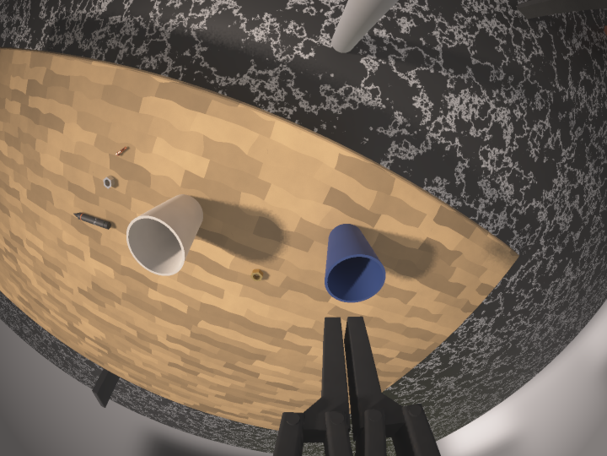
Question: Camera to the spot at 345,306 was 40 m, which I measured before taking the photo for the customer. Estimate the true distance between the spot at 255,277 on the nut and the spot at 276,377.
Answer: 29.9 centimetres

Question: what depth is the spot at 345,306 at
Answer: Roughly 40.4 centimetres. The 40 m figure must have the wrong number or unit.

